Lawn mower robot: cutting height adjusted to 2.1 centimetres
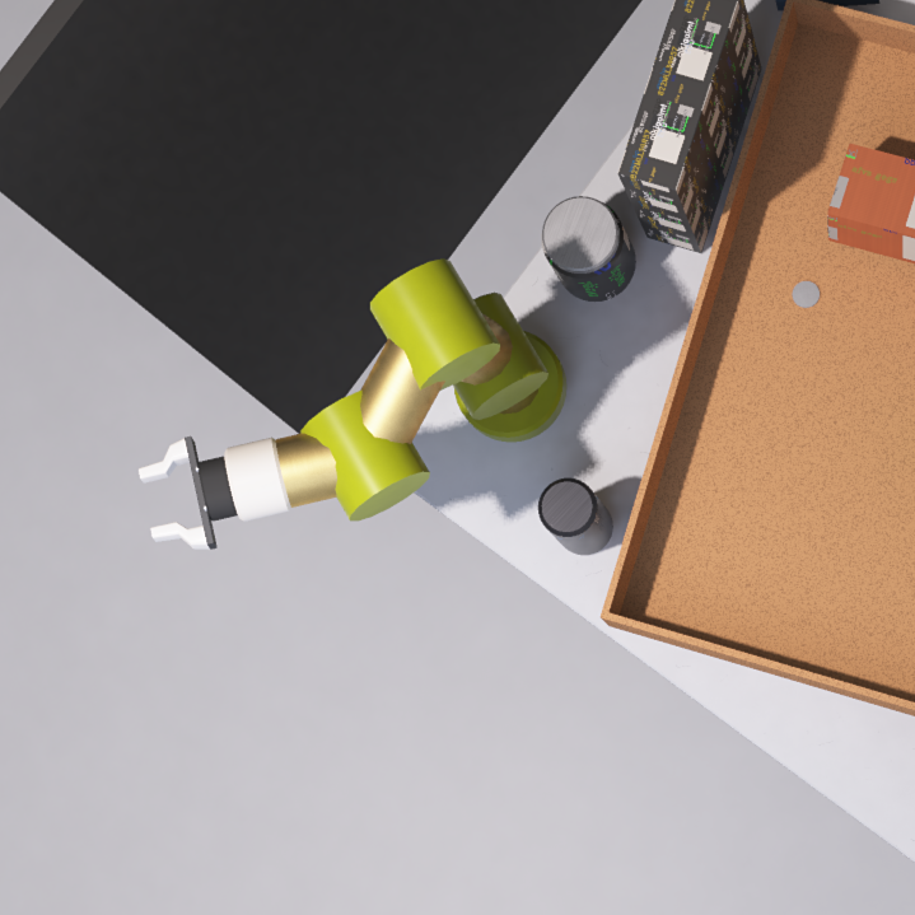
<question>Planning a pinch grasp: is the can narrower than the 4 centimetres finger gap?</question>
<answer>Nope</answer>
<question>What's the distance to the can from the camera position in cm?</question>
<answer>301</answer>
